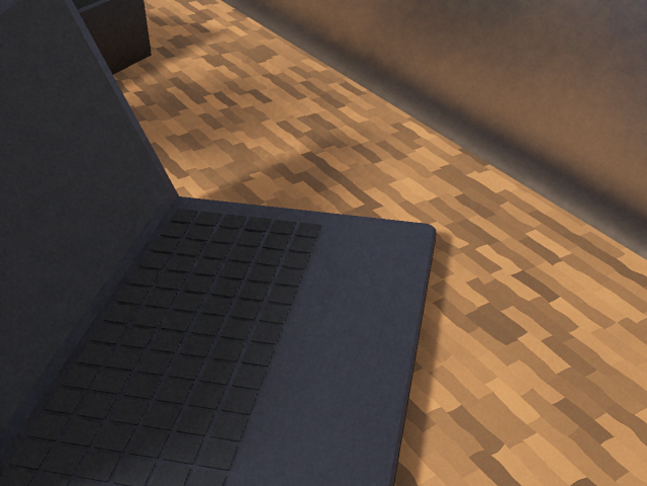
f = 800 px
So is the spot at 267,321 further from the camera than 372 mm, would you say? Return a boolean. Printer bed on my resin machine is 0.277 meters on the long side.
true

